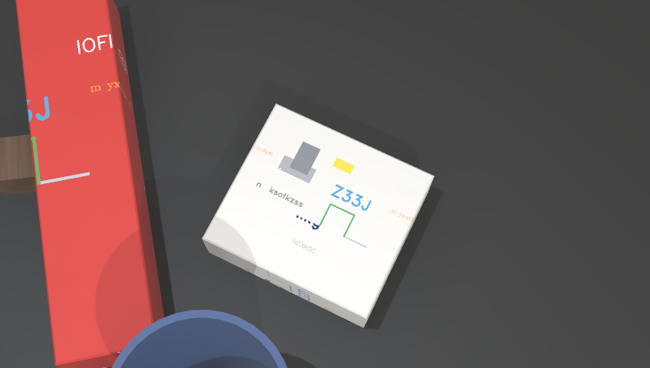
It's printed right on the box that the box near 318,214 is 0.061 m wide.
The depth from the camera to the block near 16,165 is 0.308 m.
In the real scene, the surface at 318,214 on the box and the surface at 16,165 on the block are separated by 0.107 m, point to point.
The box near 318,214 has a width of 0.061 m.
